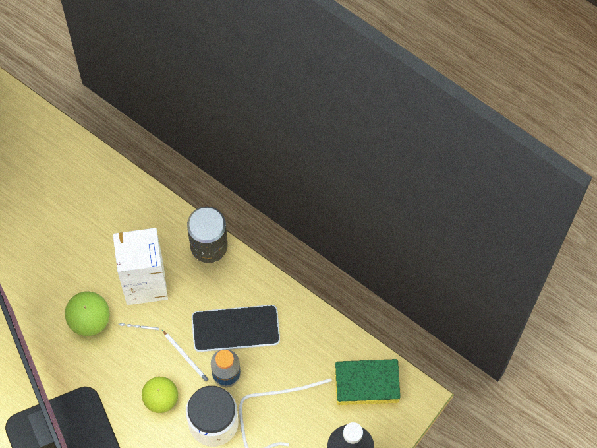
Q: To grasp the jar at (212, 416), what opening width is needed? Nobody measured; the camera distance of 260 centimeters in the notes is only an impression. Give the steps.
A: Depth ~ 318.5 cm
Edges: (188, 420), (236, 411)
Size in pixels = sqrt((236 - 188)**2 + (420 - 411)**2) = 49 px
Focal length ~ 1930 px
Real size = depth * size in pixels / focal length = 318.5 * 49 / 1930 = 8.1 cm
